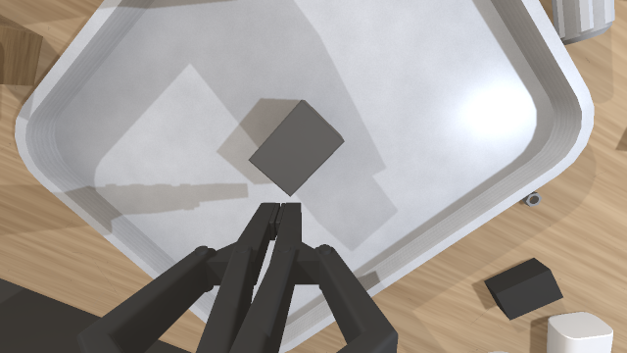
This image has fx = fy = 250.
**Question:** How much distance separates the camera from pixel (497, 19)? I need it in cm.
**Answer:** 15.5 centimeters

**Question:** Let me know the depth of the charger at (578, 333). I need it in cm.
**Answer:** 19.9 centimeters

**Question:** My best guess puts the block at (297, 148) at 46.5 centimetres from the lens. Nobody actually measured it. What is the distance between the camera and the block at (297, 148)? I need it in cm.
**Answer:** 14.8 centimeters

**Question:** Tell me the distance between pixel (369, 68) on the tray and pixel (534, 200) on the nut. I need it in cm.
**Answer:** 15.6 centimeters

